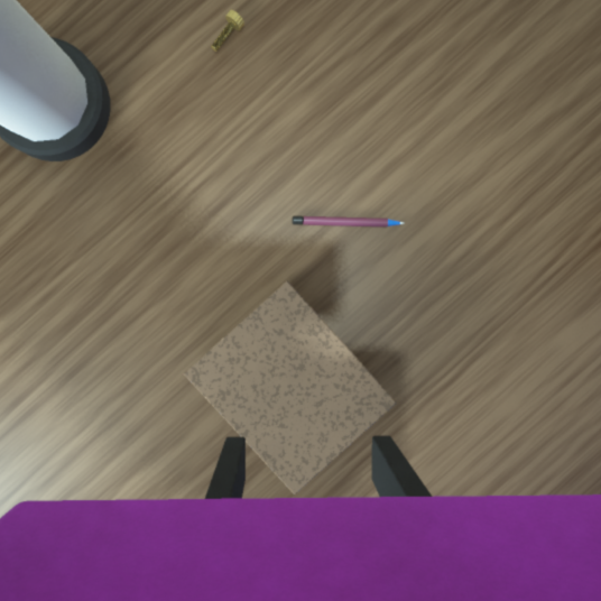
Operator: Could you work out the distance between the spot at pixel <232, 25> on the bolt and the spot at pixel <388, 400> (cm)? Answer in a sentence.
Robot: I get 30.9 centimeters.
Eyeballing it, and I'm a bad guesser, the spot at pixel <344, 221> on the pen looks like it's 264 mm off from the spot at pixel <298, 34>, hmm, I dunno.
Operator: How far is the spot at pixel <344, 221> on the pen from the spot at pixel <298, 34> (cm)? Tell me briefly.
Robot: Somewhere around 15.6 centimeters.
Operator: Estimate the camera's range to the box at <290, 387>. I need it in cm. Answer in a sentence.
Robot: The box at <290, 387> sits about 31 centimeters away.
